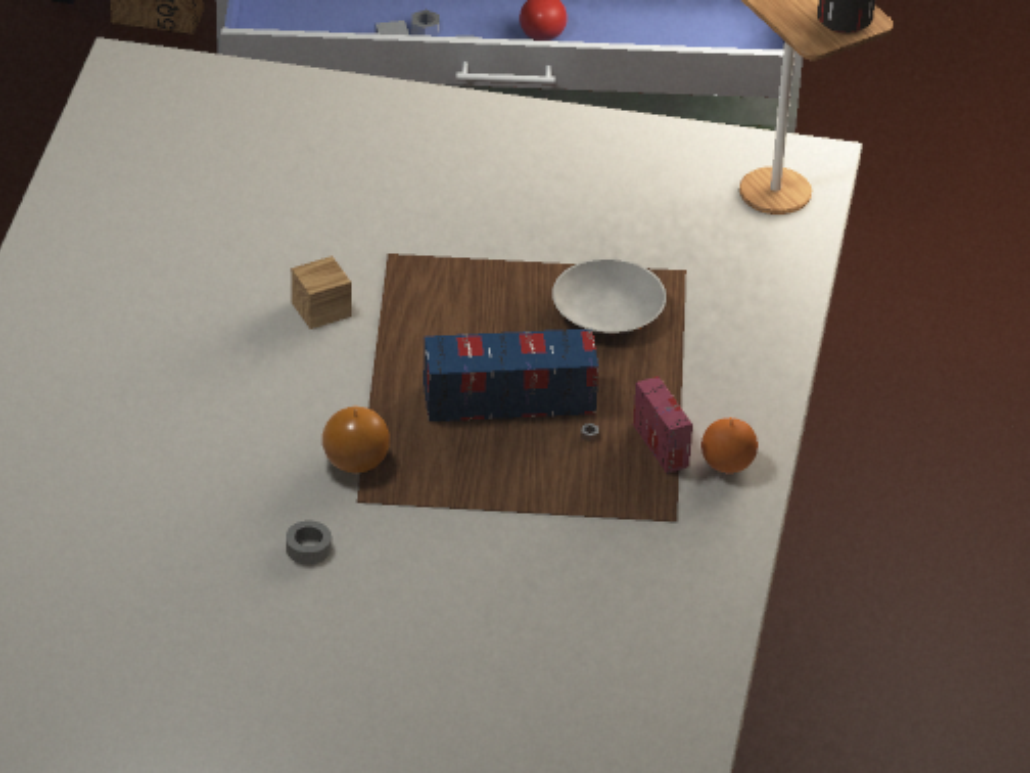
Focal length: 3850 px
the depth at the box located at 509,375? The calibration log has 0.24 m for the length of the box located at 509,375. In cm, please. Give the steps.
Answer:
Actual size = 24.0 cm, as given
Edges: (423, 379), (597, 371)
Size in pixels = sqrt((597 - 423)**2 + (379 - 371)**2) = 174 px
Distance from the camera = focal length * actual size / size in pixels = 3850 * 24.0 / 174 = 531.0 cm
